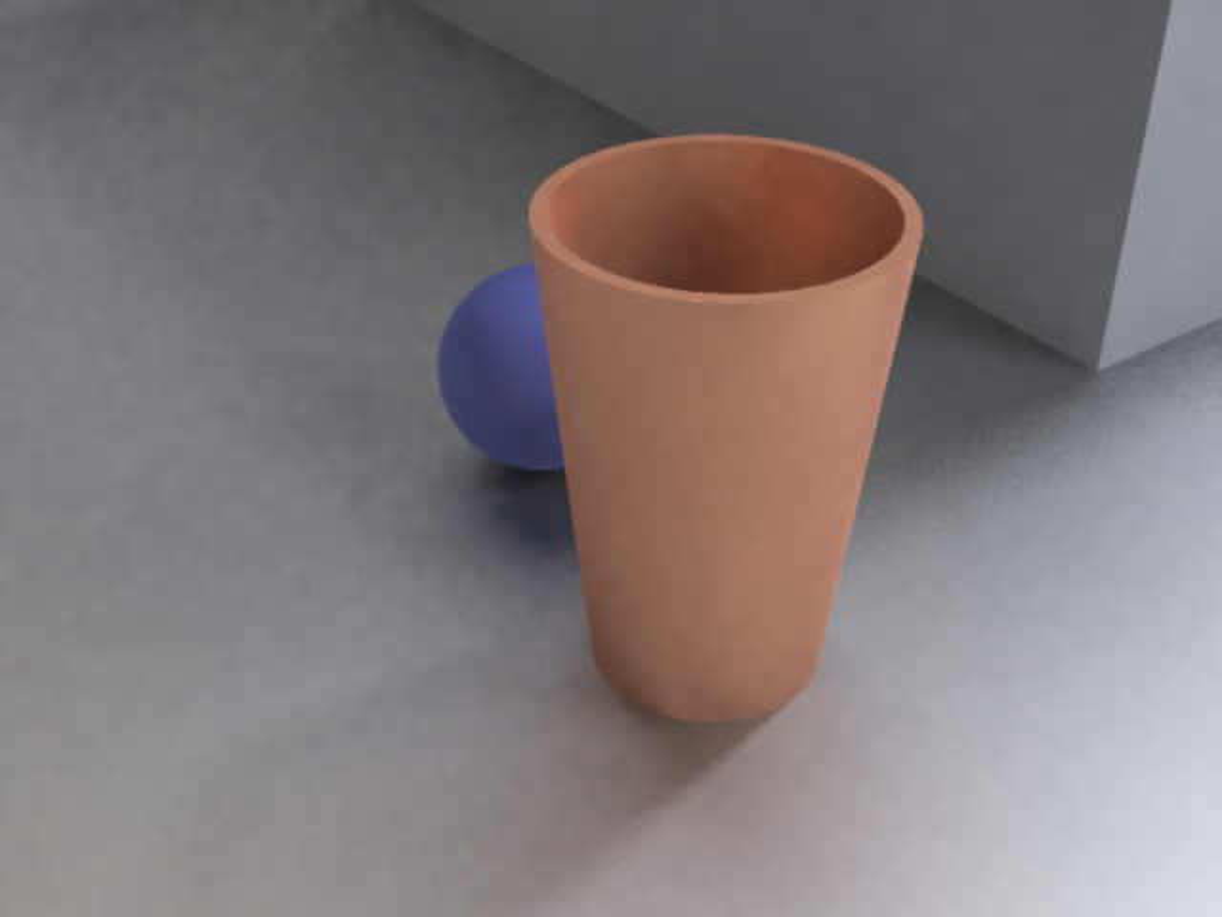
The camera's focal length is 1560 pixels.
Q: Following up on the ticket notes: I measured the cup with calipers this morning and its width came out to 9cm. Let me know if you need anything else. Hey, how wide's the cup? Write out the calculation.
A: Real size = 9.0 cm (your figure)
So the width is 9.0 cm.
